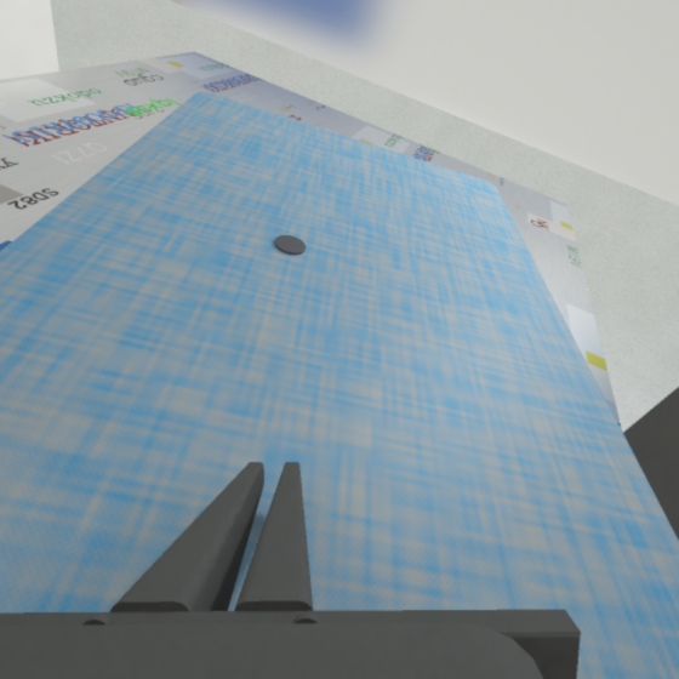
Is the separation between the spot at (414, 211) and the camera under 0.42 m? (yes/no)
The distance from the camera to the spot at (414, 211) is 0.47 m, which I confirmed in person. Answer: no
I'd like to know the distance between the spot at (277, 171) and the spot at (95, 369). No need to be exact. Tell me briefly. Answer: Straight line: 0.3 m.
